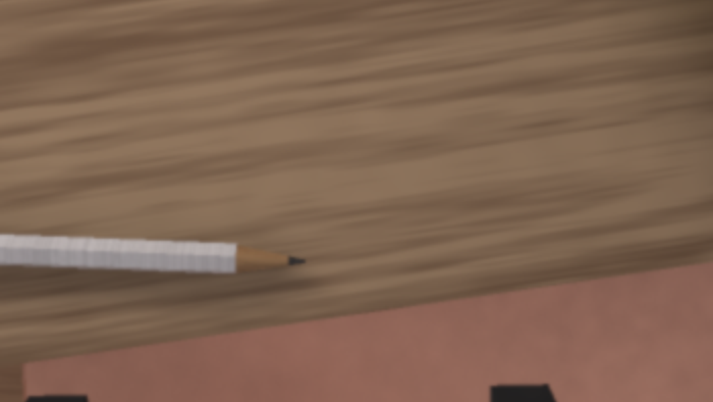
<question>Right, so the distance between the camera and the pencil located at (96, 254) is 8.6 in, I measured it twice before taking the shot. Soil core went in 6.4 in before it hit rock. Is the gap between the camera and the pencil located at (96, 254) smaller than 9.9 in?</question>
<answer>Yes</answer>
